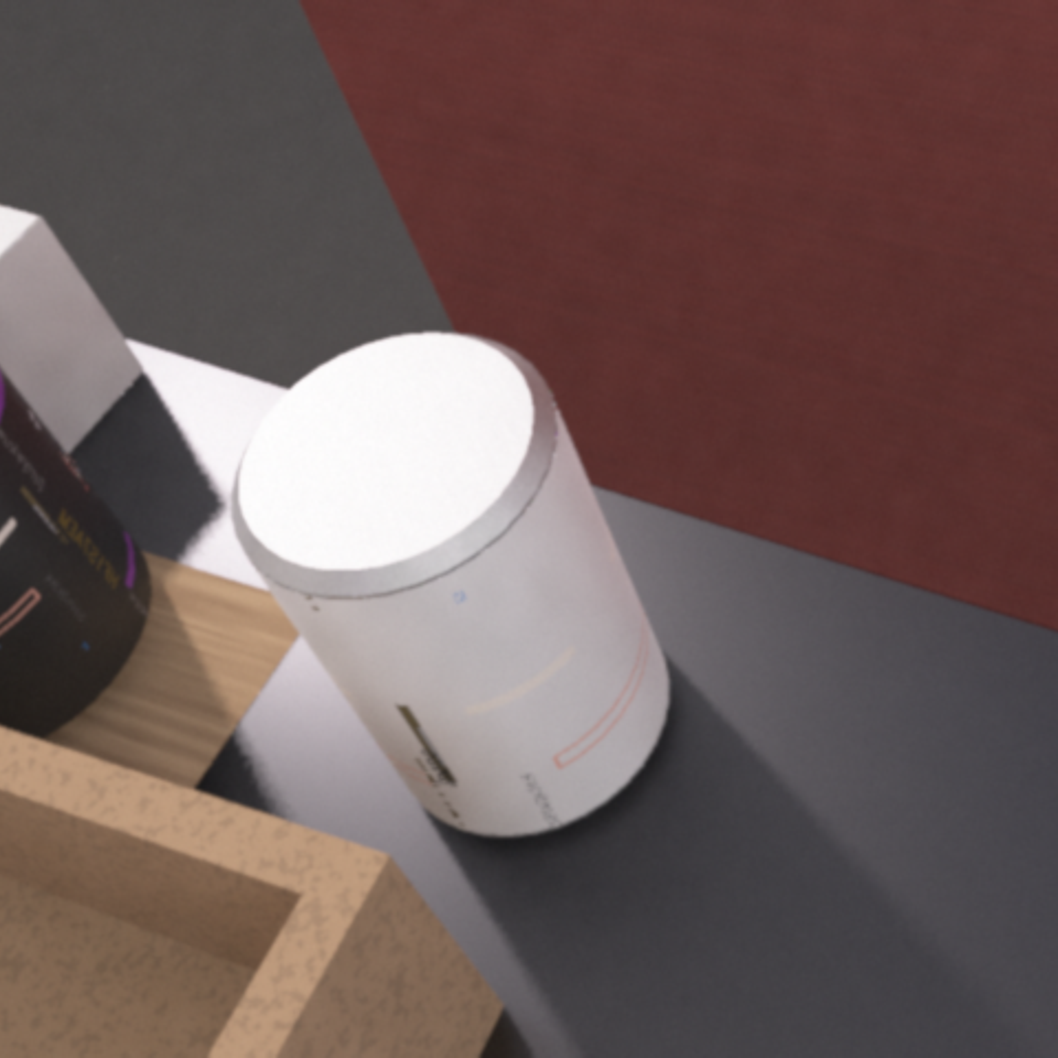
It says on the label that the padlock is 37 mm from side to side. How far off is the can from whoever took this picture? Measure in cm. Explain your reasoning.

True span ≈ 7.0 cm
Edges: (329, 673), (594, 497)
Span in pixels = √((594 − 329)² + (673 − 497)²) = 318 px
Focal length ≈ 1740 px
Depth = focal length × true span ÷ span in pixels = 1740 × 7.0 ÷ 318 = 38.3 cm
